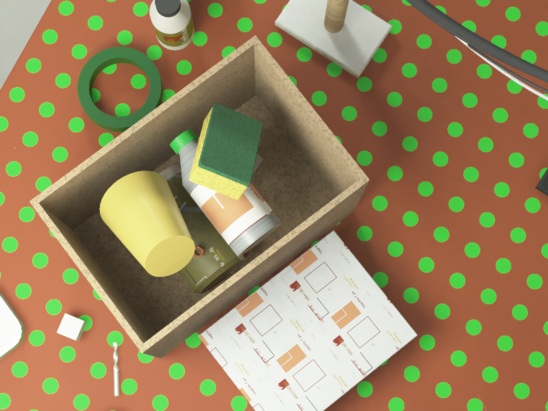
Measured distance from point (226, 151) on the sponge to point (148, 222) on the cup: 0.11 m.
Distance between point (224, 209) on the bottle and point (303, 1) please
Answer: 0.34 m
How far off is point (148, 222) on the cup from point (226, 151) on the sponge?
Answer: 0.11 m
